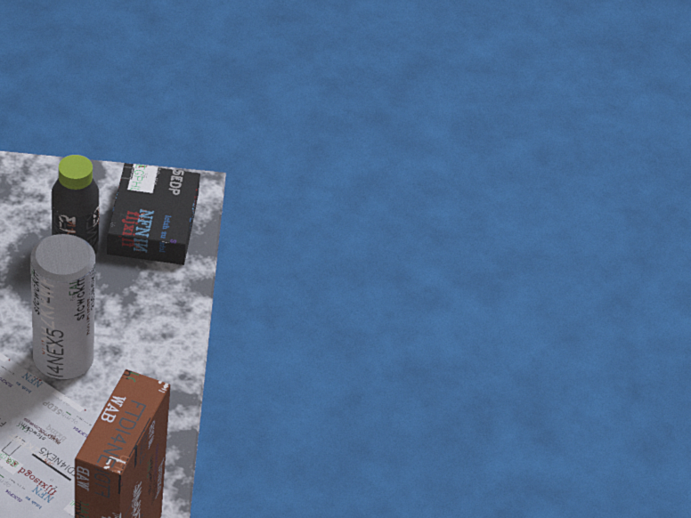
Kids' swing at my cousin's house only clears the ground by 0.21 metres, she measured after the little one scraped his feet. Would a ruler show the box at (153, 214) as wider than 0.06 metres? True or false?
True
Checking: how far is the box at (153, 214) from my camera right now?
1.66 metres
